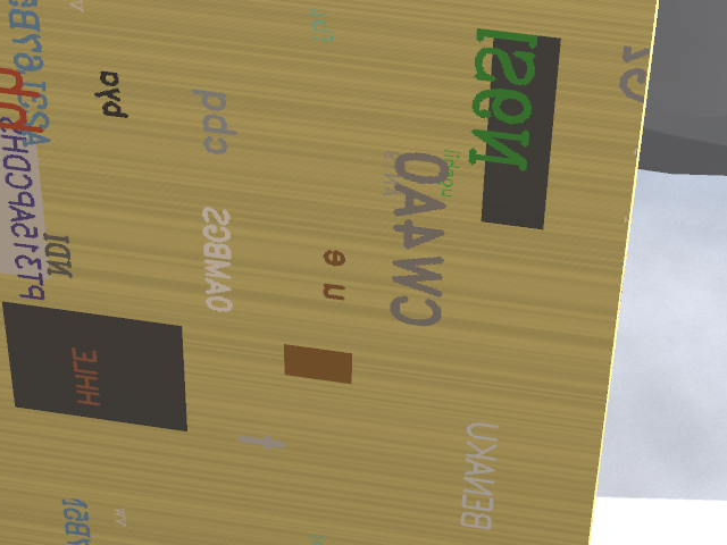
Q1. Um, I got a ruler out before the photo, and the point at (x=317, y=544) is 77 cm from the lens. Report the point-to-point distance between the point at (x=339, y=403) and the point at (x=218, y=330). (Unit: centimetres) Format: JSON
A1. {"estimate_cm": 4.6}

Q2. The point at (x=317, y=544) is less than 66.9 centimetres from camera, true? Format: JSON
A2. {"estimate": false}

